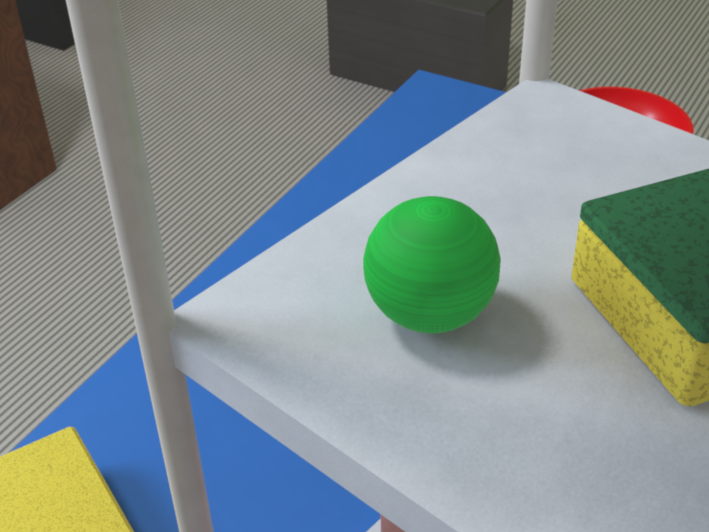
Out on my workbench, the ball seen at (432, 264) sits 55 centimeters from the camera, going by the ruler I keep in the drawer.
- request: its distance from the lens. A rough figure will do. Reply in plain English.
The distance from the camera to the ball seen at (432, 264) is 55 centimeters.
